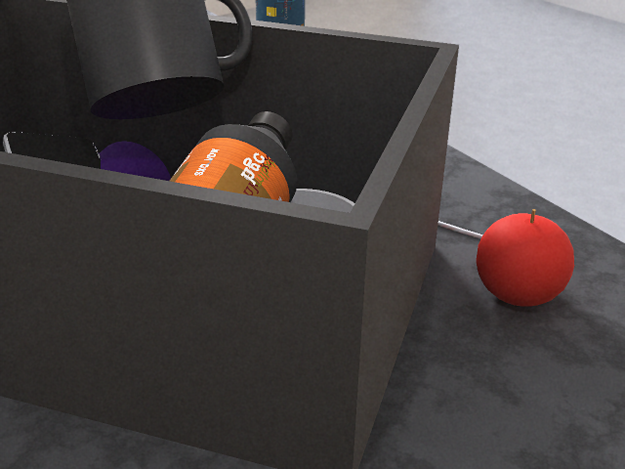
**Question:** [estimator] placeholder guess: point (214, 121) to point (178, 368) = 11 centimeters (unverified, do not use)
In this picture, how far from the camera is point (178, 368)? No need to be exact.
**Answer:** 45 centimeters

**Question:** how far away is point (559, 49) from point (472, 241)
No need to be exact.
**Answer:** 304 centimeters

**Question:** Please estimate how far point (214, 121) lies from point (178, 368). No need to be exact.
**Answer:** 26 centimeters

